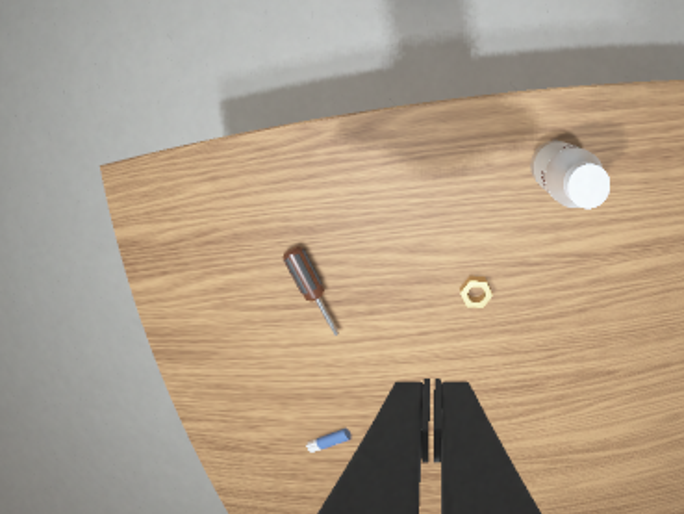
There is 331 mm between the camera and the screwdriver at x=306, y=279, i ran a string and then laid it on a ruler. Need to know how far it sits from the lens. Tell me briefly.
The stated value is 331 mm.

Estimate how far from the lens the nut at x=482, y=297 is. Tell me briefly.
The camera is 316 mm from the nut at x=482, y=297.

